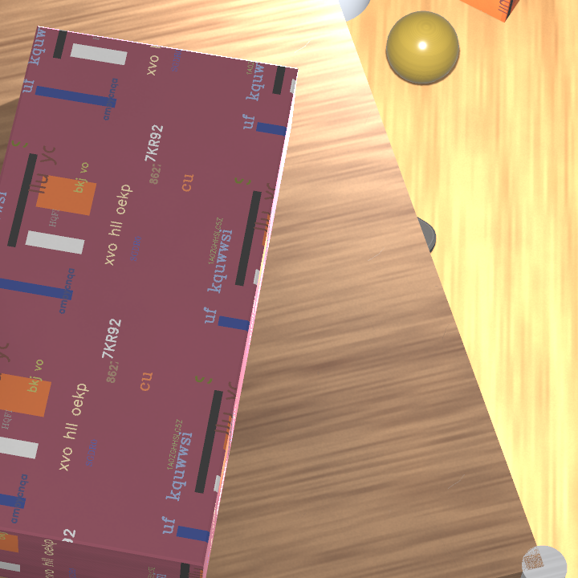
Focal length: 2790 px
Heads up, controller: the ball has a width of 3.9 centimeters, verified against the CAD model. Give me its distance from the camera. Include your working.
Real size = 3.9 cm (given)
Edges: (386, 47), (458, 47)
Size in the image = 458 − 386 = 72 px
Distance = focal length × real size / size in the image = 2790 × 3.9 / 72 = 151.1 cm
